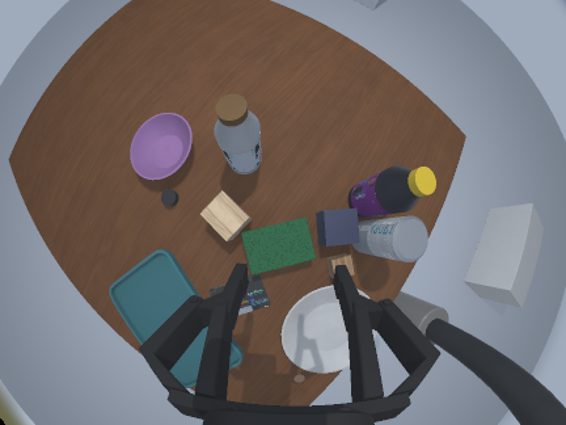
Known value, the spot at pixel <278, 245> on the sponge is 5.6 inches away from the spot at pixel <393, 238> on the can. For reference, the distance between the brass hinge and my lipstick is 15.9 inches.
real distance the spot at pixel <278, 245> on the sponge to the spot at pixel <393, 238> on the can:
5.6 inches
